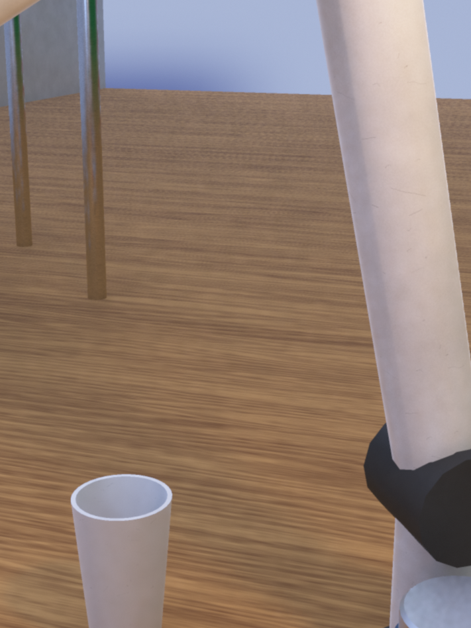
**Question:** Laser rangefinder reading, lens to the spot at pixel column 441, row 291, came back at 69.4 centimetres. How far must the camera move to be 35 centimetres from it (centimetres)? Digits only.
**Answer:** 34.4

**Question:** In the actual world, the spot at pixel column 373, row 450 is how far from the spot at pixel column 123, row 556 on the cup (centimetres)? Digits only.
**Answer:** 22.1

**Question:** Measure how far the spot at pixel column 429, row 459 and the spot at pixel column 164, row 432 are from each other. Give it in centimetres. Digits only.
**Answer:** 66.9

